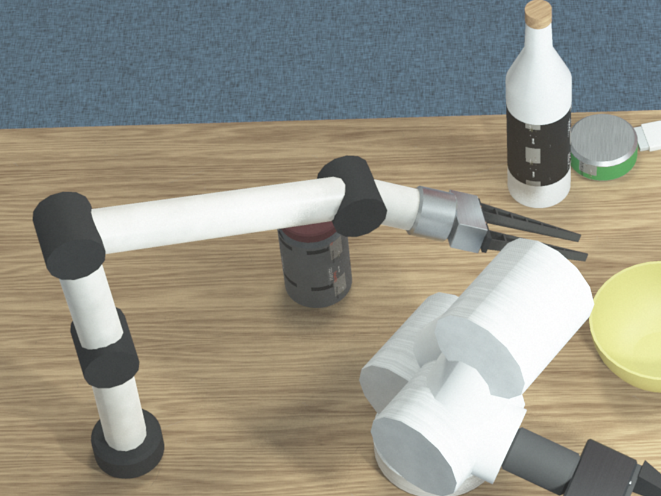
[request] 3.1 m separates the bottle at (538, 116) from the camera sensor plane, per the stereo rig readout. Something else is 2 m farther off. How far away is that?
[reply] 5.1 m
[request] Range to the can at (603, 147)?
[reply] about 3.25 m
